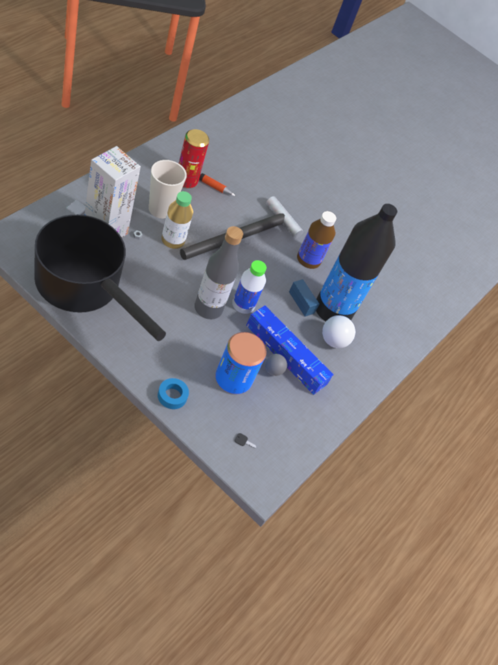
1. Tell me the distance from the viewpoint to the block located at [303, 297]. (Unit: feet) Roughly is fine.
5 feet.
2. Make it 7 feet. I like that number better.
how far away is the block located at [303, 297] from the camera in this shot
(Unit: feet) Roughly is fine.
5 feet.
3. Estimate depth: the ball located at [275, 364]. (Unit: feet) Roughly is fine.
5 feet.
